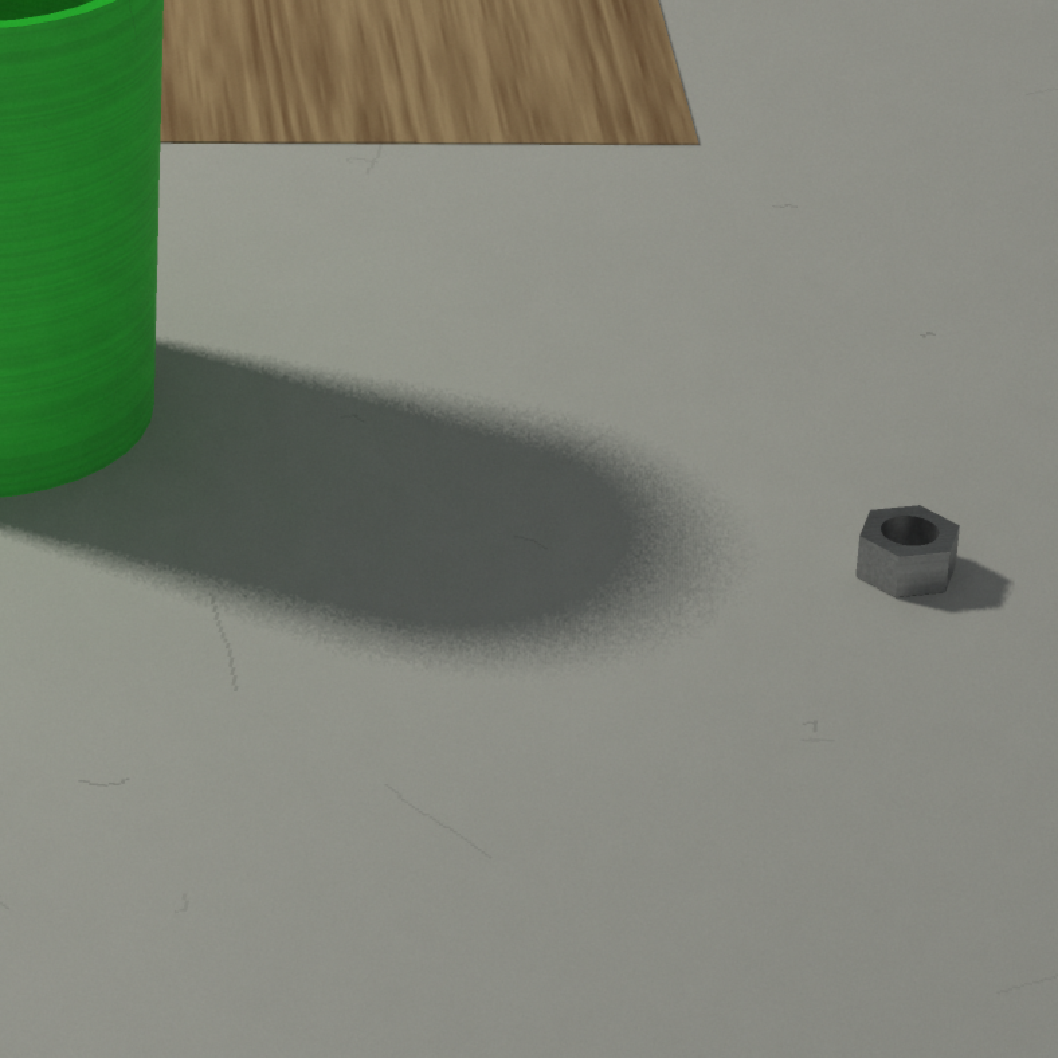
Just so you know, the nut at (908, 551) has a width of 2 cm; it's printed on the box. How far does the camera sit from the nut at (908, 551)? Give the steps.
Real span = 2.0 cm (from the question)
Edges: (858, 546), (954, 555)
Apparent span = √((954 − 858)² + (555 − 546)²) = 96 px
Focal length ≈ 5750 px
Distance = focal length × real span / apparent span = 5750 × 2.0 / 96 = 119.8 cm
